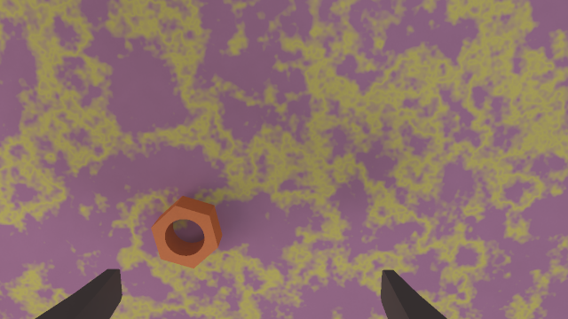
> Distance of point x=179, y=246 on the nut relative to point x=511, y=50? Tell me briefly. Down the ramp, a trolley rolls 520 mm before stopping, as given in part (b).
Around 164 mm.
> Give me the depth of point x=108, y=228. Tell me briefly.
Close to 200 mm.
